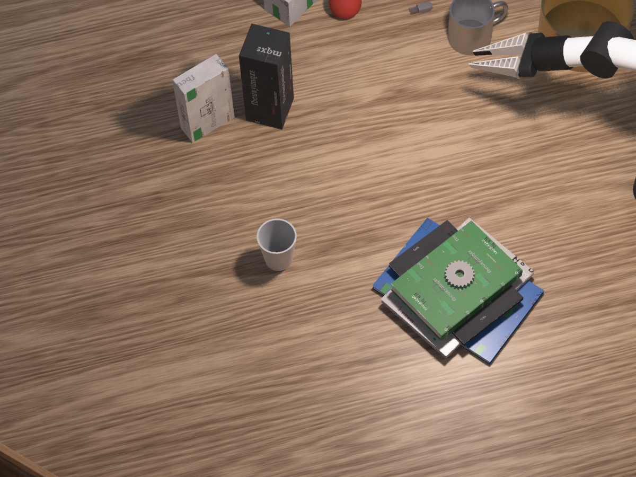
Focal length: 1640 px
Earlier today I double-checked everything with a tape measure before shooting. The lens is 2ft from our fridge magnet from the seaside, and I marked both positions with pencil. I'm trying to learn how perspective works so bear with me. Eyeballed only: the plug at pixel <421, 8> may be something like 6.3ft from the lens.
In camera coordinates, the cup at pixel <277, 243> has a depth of 9.5ft.
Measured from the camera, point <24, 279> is 9.5ft away.
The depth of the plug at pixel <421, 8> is 10.3ft.
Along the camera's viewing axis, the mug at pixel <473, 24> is 10.3ft out.
